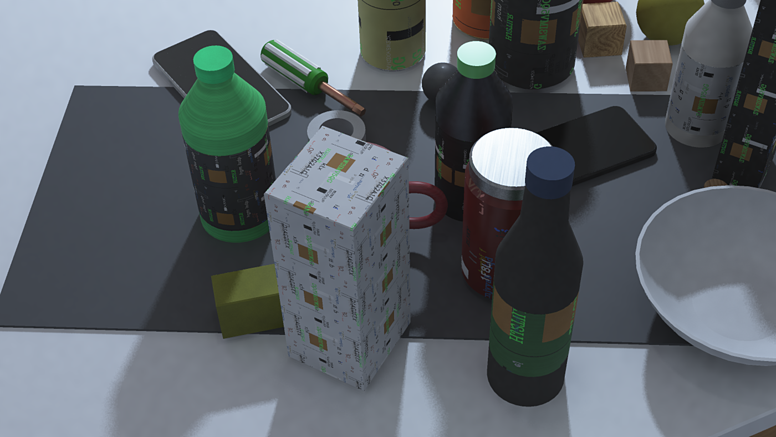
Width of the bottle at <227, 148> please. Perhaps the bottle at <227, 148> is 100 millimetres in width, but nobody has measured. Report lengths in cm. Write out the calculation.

Depth ≈ 90.6 cm
Edge pixels: (186, 150), (269, 137)
Apparent size = √((269 - 186)² + (150 - 137)²) = 84 px
Focal length ≈ 1130 px
Physical size = depth × apparent size / focal length = 90.6 × 84 / 1130 = 6.7 cm
